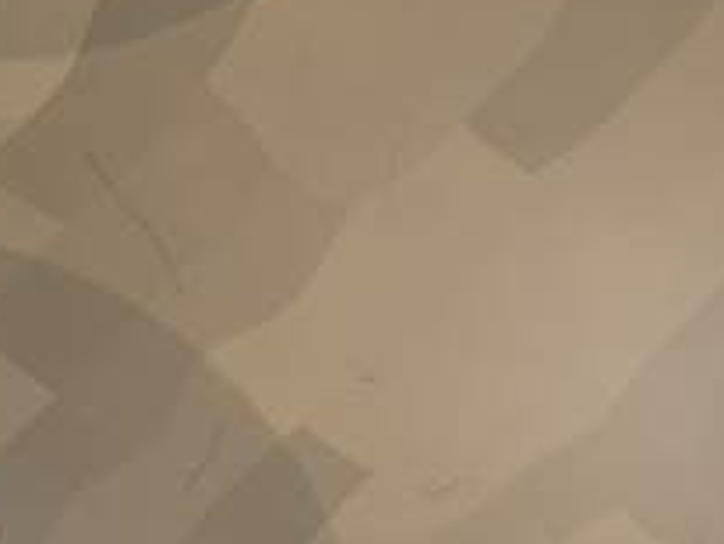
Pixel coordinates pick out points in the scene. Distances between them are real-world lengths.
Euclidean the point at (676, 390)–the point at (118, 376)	7 centimetres
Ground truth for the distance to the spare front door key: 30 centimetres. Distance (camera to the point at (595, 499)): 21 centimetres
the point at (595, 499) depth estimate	21 centimetres
